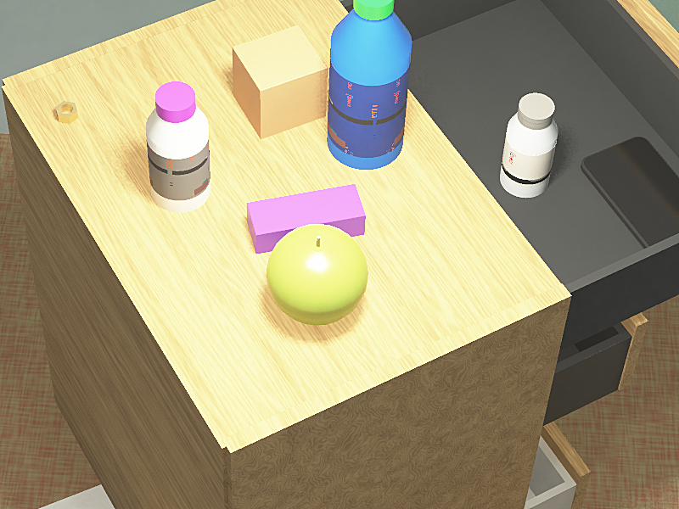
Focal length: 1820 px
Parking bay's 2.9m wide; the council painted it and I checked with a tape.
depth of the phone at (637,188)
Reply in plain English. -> The camera is 1.59m from the phone at (637,188).
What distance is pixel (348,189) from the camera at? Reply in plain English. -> It's 1.41m away.
